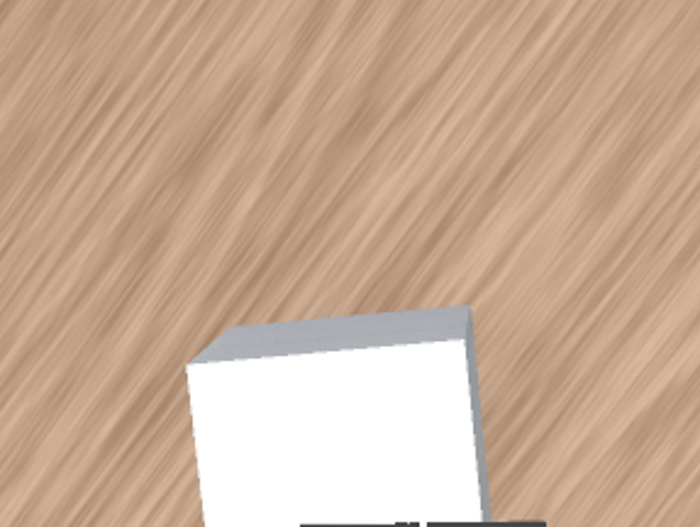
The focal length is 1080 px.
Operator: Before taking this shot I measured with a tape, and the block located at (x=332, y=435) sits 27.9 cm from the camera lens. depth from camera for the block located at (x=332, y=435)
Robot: 27.9 cm
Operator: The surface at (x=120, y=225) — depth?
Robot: 32.4 cm
